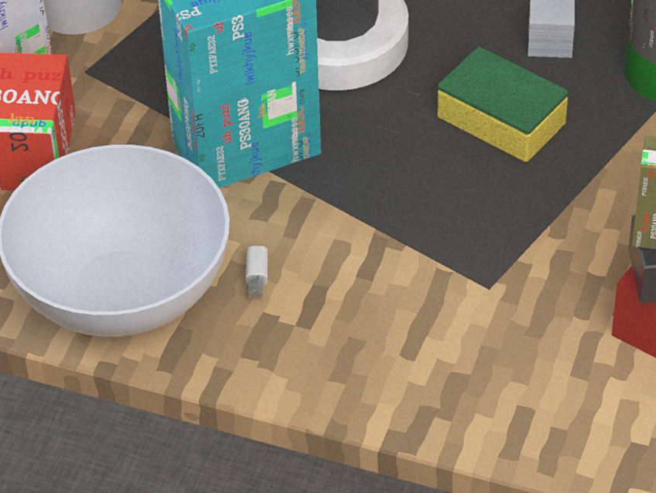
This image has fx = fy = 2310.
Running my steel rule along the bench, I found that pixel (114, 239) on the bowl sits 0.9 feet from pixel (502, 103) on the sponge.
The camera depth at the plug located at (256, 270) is 4.8 feet.
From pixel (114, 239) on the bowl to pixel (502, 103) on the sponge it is 0.9 feet.
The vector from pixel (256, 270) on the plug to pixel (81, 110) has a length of 0.7 feet.
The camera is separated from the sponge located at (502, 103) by 5.1 feet.
